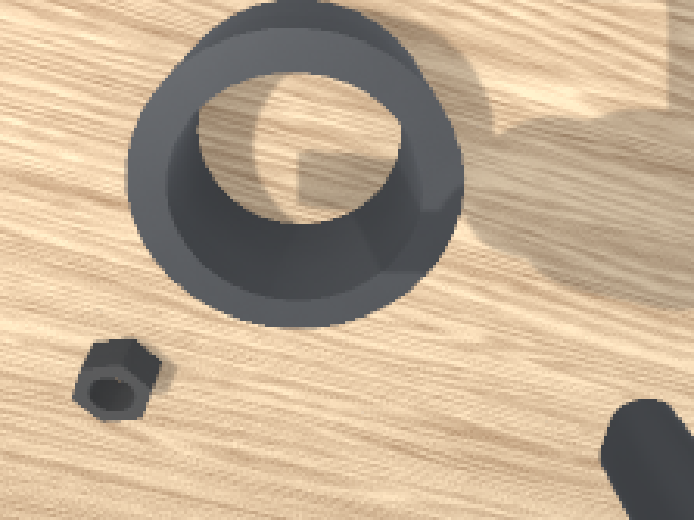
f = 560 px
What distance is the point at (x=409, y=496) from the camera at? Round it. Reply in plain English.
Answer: In camera coordinates, the point at (x=409, y=496) has a depth of 0.33 m.
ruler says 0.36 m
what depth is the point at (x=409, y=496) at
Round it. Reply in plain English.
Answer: The z-distance from the camera to the point at (x=409, y=496) is 0.36 m.
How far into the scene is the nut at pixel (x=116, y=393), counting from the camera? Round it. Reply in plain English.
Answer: The nut at pixel (x=116, y=393) has a depth from the camera of 0.29 m.
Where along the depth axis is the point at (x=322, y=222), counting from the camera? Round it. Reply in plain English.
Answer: The depth of the point at (x=322, y=222) is 0.25 m.
